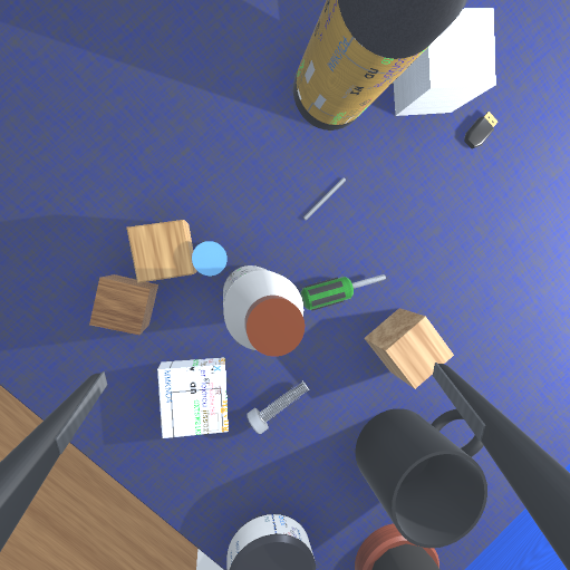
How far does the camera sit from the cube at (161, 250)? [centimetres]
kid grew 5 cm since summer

28 cm

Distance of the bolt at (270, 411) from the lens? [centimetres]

33 cm

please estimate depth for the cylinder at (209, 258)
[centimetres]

28 cm

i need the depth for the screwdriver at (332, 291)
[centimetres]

33 cm

